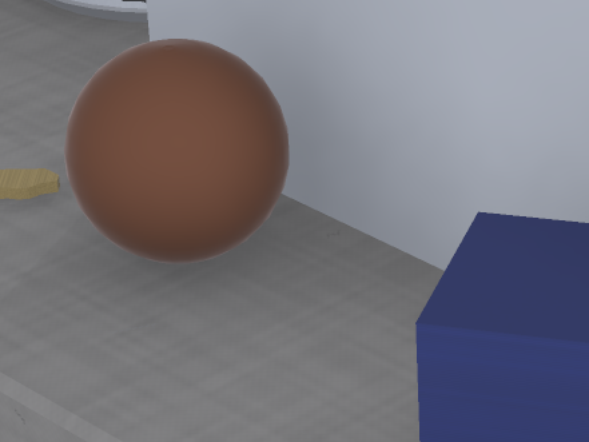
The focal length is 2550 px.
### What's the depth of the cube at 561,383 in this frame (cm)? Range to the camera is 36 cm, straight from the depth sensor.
36 cm

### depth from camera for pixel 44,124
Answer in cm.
51 cm

